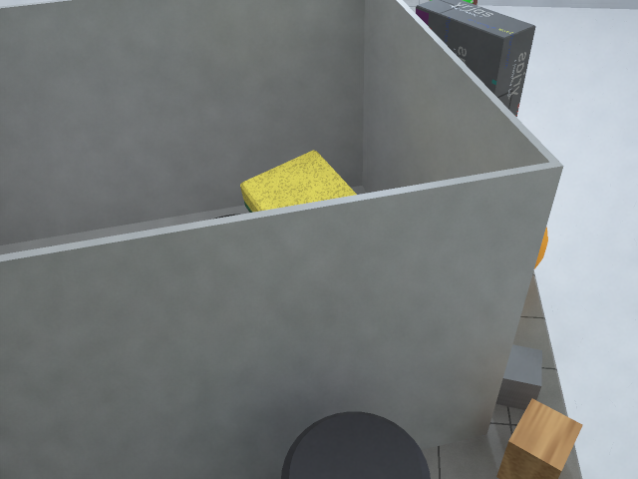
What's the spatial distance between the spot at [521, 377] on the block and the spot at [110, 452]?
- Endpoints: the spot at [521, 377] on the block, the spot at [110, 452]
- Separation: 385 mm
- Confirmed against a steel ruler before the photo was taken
385 mm
